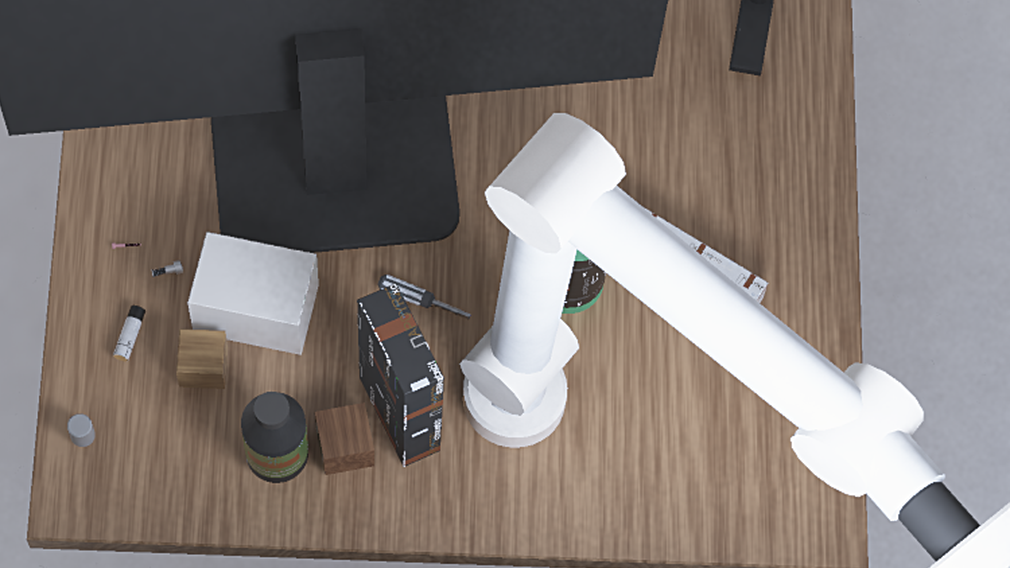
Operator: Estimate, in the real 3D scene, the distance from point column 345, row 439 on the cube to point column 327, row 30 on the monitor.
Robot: 36 centimetres
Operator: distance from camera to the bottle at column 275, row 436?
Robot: 230 centimetres
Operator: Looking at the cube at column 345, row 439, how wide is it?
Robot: 4 centimetres
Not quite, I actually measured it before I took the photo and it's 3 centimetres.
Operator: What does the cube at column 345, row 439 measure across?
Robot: 3 centimetres
